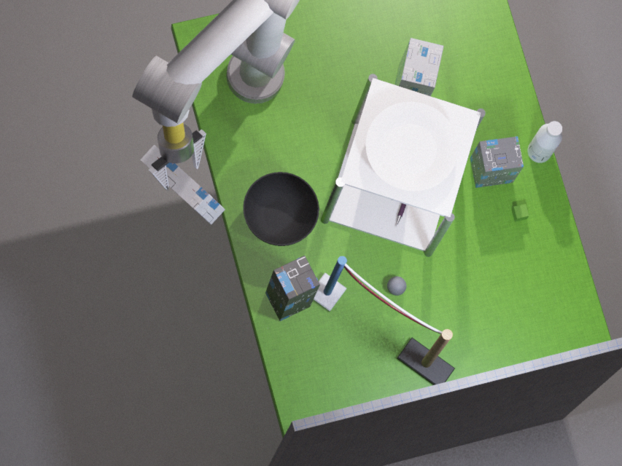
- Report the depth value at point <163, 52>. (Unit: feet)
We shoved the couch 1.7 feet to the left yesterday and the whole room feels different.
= 18.4
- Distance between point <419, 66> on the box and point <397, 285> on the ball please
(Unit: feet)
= 1.5
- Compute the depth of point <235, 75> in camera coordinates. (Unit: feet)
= 16.1
